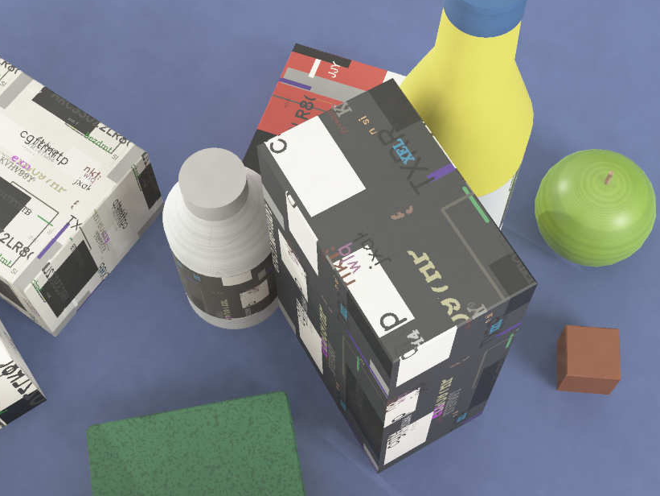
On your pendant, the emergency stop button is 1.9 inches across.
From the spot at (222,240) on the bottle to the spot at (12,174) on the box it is 4.9 inches.
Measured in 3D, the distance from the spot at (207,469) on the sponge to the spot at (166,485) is 0.8 inches.
